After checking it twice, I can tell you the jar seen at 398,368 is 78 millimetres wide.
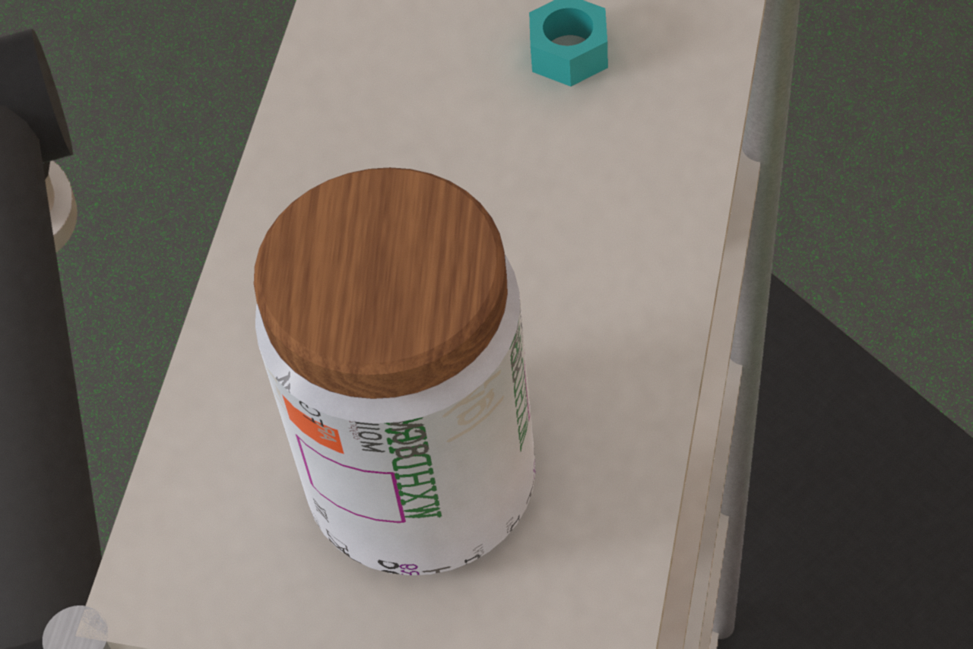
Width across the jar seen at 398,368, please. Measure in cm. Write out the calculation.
Real size: about 7.8 cm (your figure)
There's nothing to calculate: the width is 7.8 cm.
